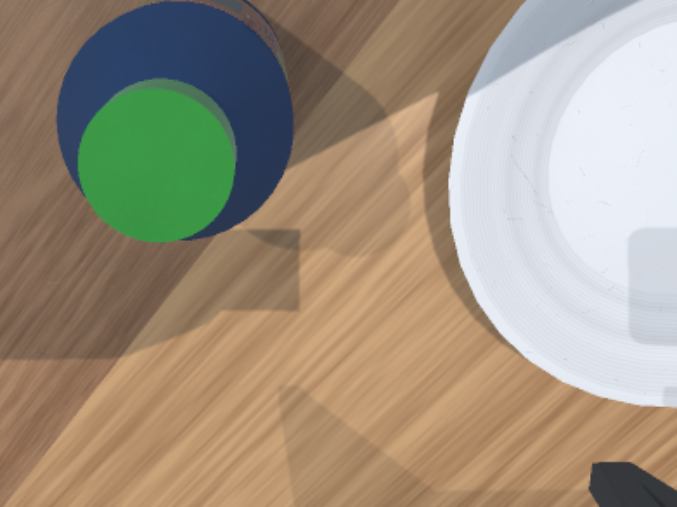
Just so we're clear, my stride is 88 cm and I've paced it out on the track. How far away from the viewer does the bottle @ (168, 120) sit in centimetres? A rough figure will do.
17
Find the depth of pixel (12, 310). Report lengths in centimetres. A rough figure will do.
32
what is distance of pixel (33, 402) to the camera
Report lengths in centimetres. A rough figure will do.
33
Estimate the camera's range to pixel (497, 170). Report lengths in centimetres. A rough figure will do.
30
